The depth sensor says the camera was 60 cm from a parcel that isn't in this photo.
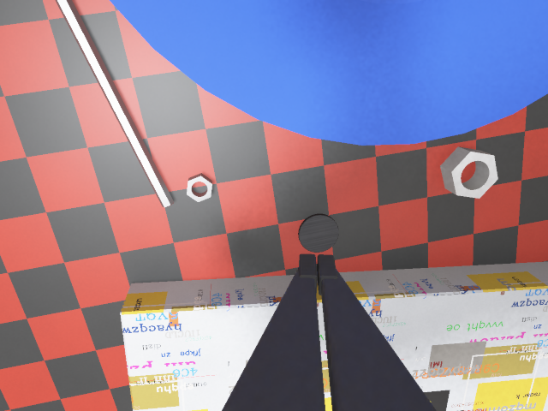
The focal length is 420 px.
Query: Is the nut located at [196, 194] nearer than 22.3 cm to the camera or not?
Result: Yes.
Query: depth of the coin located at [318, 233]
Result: 18.6 cm.
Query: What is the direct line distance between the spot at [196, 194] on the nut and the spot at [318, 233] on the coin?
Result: 5.5 cm.
